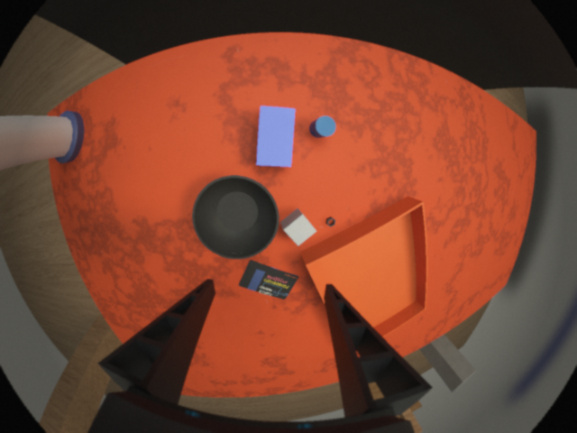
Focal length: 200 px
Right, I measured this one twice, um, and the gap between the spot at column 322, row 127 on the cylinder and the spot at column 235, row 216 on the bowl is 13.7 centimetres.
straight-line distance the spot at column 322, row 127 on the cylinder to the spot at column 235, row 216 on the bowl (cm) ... 13.7
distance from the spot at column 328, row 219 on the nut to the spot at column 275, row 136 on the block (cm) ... 11.8
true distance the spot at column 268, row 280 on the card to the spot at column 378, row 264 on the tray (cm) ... 16.8
